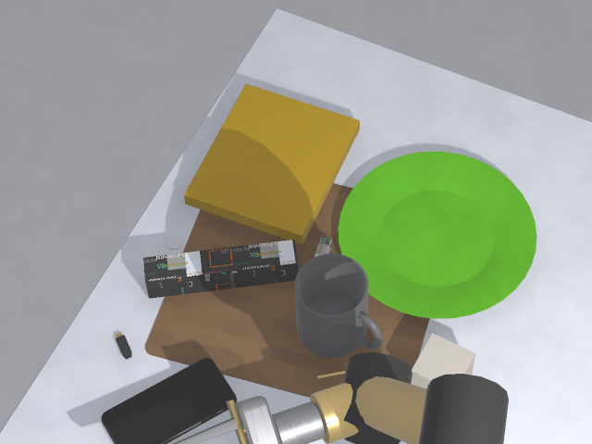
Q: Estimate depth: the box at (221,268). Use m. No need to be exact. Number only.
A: 1.9
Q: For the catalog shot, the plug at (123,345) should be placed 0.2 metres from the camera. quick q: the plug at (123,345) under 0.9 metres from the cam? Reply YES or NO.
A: NO.
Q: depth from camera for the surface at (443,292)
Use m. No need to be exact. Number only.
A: 1.9
